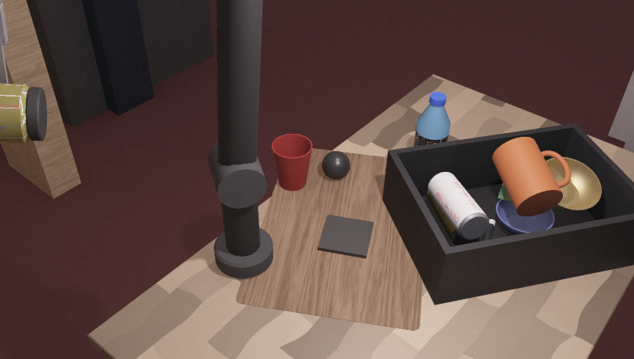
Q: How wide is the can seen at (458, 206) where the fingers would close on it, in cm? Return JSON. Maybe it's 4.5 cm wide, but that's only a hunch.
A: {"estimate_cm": 5.1}
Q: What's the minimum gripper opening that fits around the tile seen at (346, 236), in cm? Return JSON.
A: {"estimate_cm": 8.5}
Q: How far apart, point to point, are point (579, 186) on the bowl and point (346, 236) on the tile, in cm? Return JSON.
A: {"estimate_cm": 42.8}
